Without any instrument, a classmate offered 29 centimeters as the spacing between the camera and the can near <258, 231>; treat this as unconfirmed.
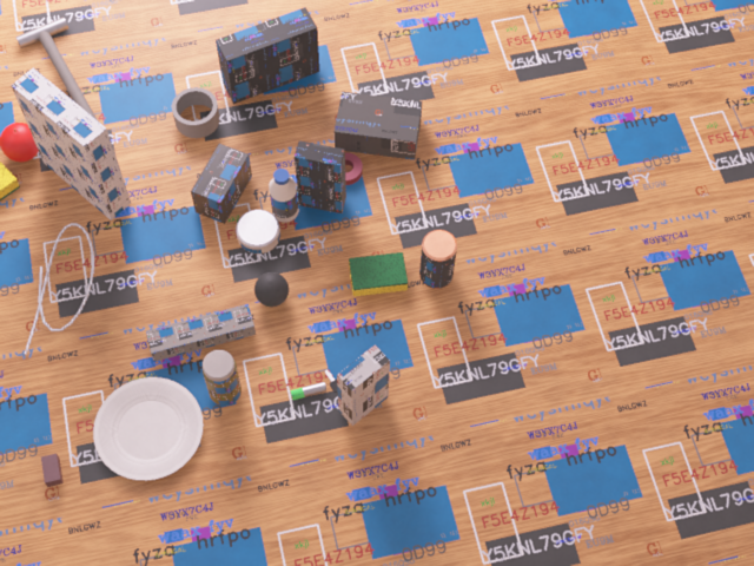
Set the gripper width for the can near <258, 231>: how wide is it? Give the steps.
Depth ~ 237.1 cm
Edges: (237, 231), (279, 231)
Size in pixels = 279 - 237 = 42 px
Focal length ~ 1210 px
Actual size = depth * size in pixels / focal length = 237.1 * 42 / 1210 = 8.2 cm
